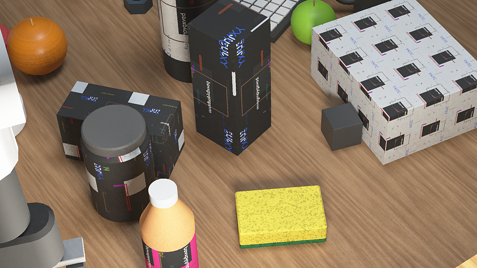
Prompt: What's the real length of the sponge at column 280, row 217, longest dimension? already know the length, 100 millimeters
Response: 100 millimeters

